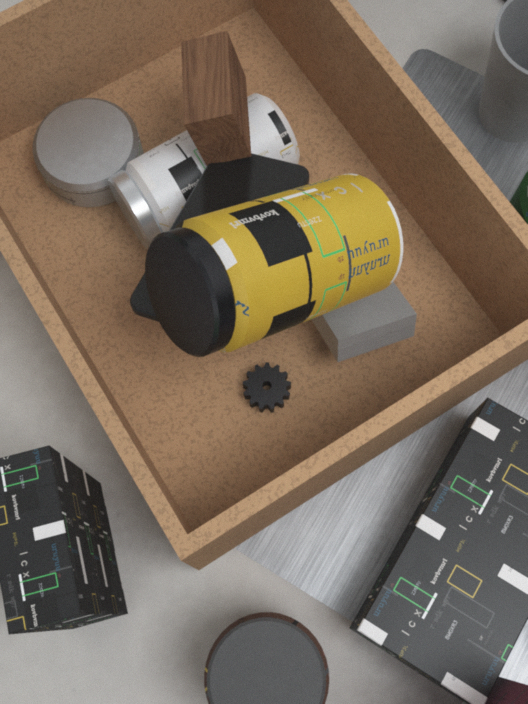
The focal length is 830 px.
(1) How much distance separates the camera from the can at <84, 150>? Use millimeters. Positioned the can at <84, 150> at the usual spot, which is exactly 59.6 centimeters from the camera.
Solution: 596
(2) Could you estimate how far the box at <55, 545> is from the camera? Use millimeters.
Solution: 415
